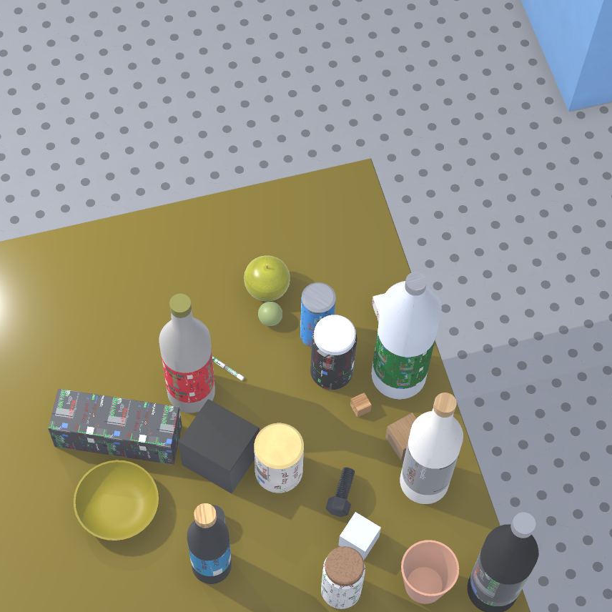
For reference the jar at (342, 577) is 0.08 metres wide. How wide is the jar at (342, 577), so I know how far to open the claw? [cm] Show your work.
Real size = 8.0 cm (given)
So the width is 8.0 cm.
